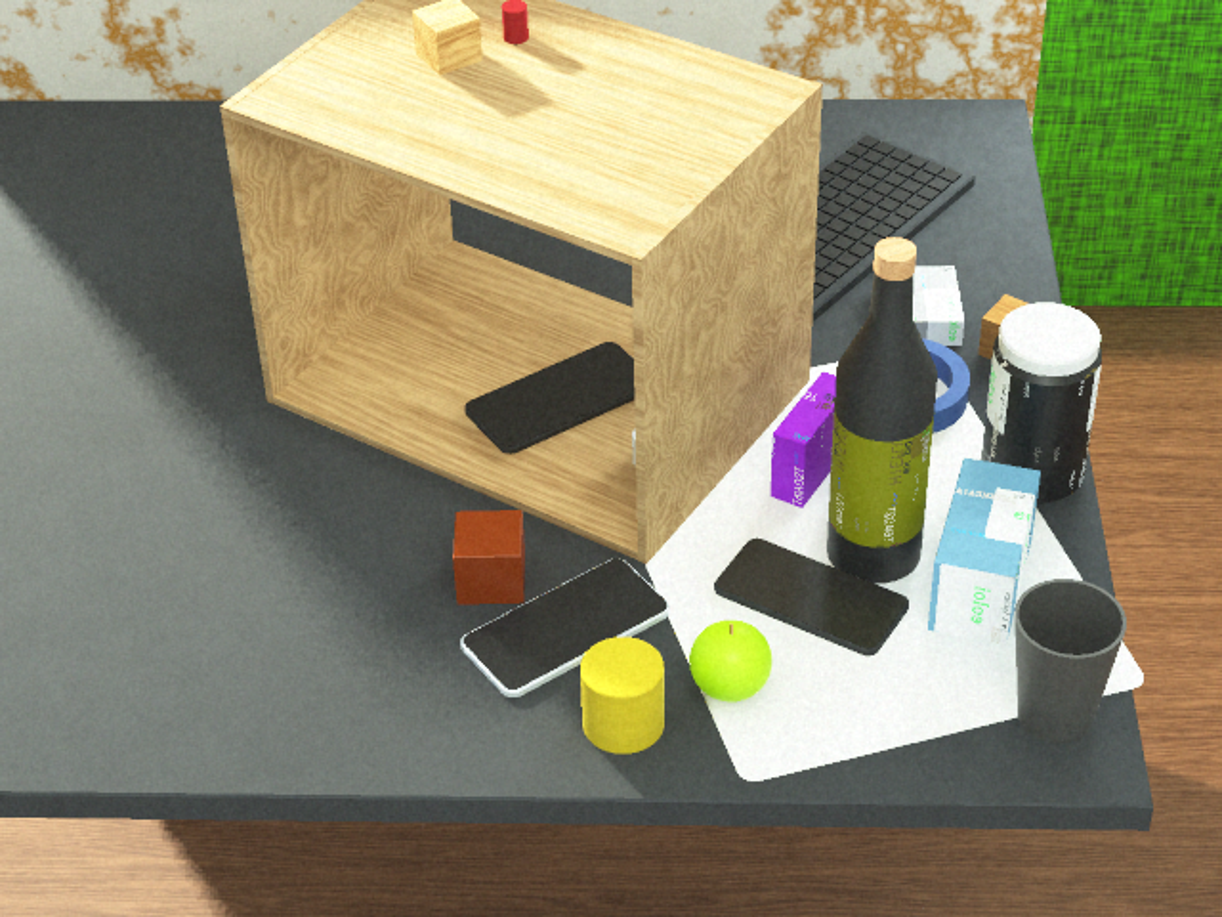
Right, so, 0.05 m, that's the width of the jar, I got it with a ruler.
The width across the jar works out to 0.05 m.
